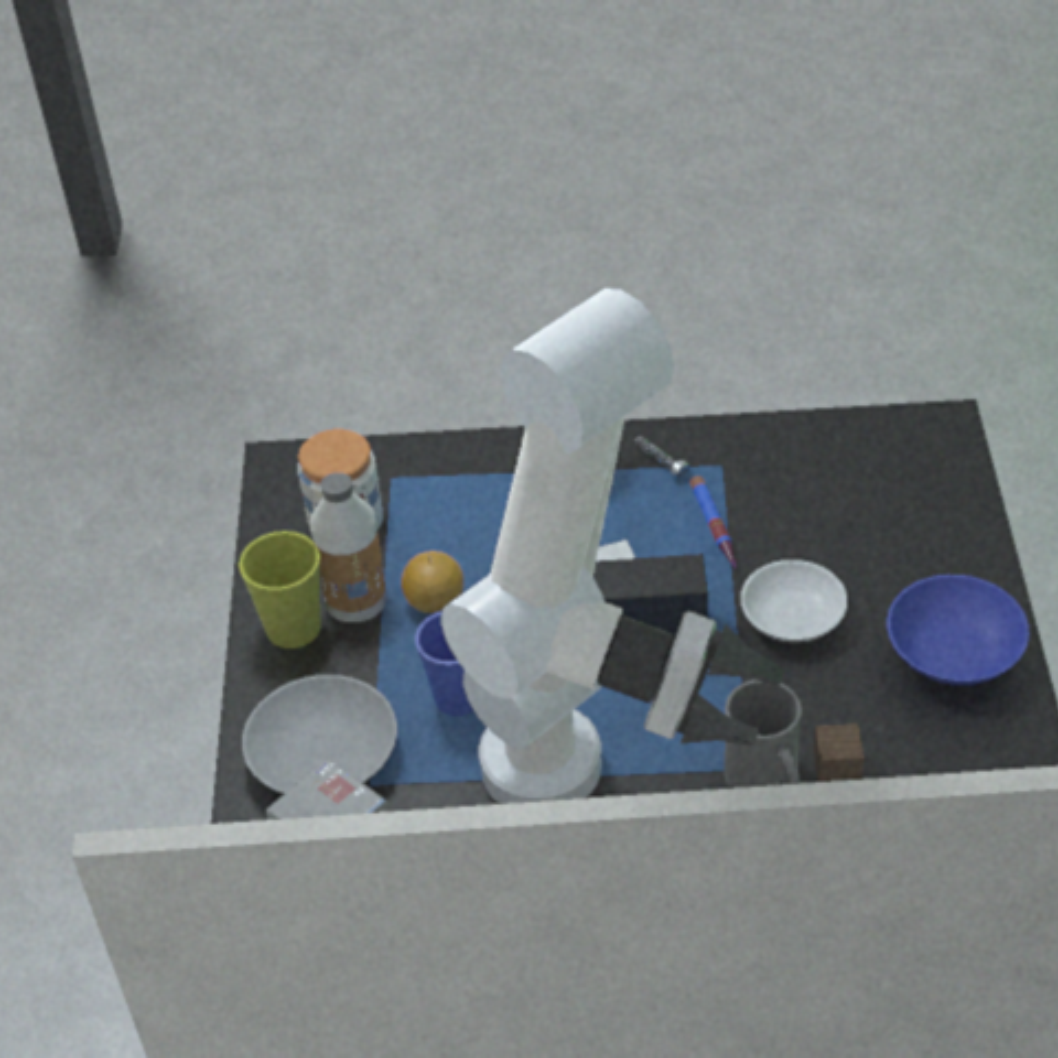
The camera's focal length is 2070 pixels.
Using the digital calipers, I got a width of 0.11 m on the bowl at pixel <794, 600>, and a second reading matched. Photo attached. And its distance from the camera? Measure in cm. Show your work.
Physical size ~ 11.0 cm (from the question)
Endpoints: (741, 600), (845, 600)
Size in pixels = 845 - 741 = 104 px
Distance = focal length * physical size / size in pixels = 2070 * 11.0 / 104 = 218.9 cm
